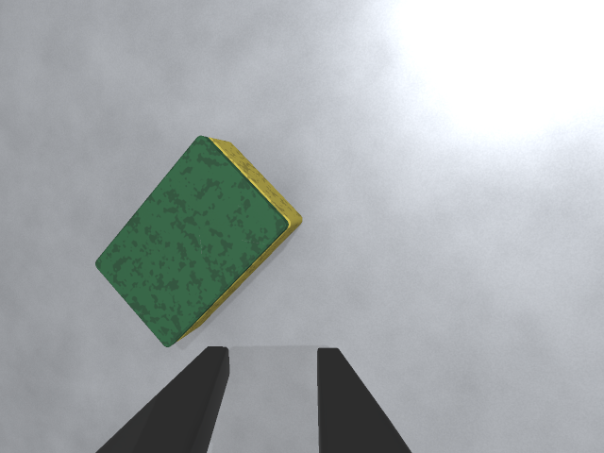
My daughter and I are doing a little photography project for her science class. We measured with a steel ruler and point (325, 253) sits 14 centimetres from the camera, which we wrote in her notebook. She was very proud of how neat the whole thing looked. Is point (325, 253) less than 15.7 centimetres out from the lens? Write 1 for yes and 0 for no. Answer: 1
